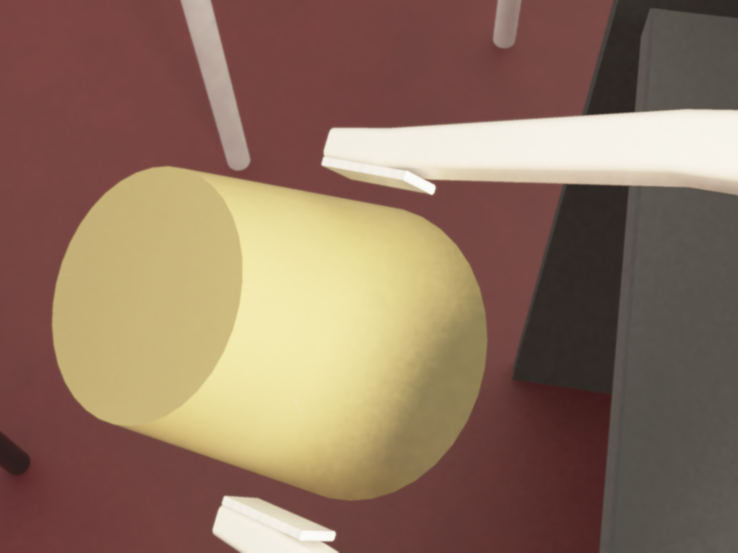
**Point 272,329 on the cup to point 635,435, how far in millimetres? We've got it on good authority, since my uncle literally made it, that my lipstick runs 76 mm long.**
296 mm

